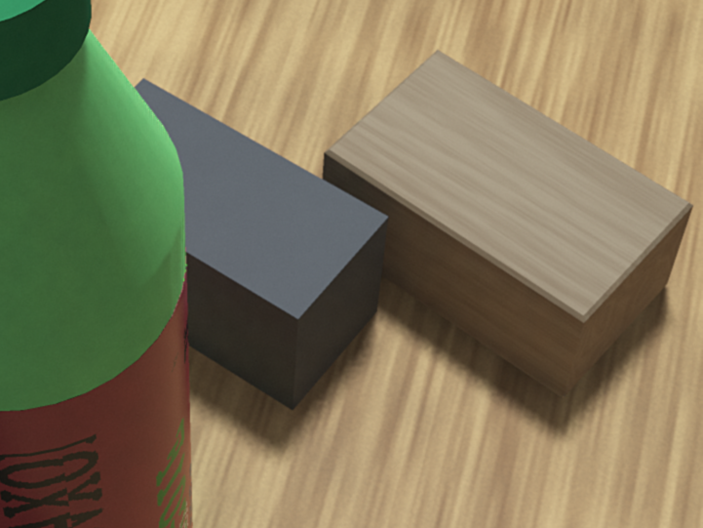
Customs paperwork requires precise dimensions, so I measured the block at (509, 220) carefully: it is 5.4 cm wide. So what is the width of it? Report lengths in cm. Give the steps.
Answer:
Physical size ~ 5.4 cm (given)
So the width is 5.4 cm.
